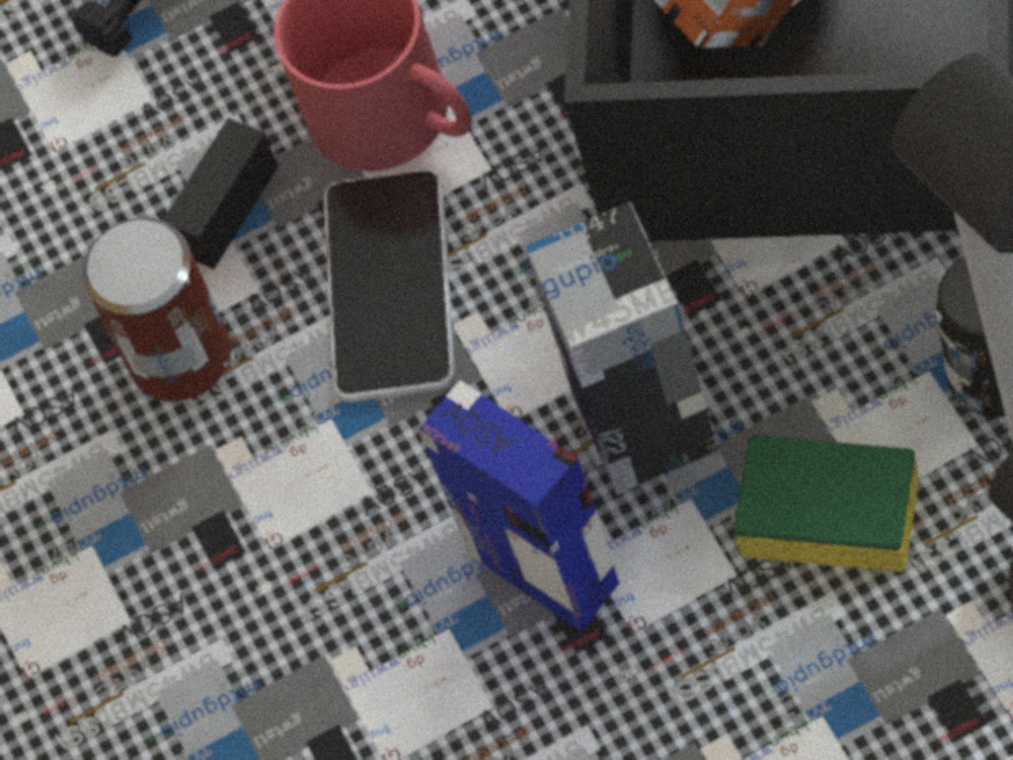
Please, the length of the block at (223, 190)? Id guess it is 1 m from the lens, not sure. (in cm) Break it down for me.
Distance from the camera ≈ 276.9 cm
Edge pixels: (188, 245), (259, 131)
Span in the image = √((259 − 188)² + (245 − 131)²) = 134 px
Focal length ≈ 4450 px
Real span = distance from the camera × span in the image ÷ focal length = 276.9 × 134 ÷ 4450 = 8.3 cm
